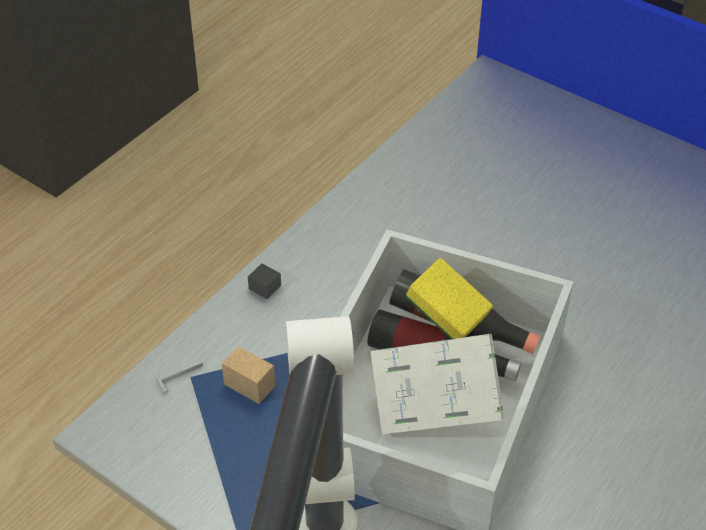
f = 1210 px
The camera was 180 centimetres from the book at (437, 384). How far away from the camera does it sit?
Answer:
It's 180 centimetres.
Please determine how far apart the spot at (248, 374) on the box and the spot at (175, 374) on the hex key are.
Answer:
14 centimetres
